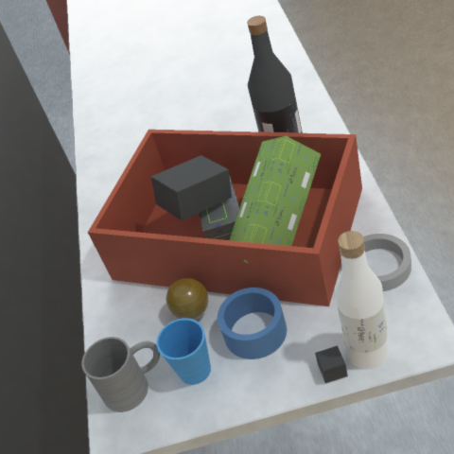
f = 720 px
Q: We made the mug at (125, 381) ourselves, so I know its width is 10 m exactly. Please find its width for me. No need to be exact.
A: I think there's been a mix-up: it looks like 10 centimeters, not 10 m.
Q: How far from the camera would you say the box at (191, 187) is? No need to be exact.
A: approx. 112 centimeters
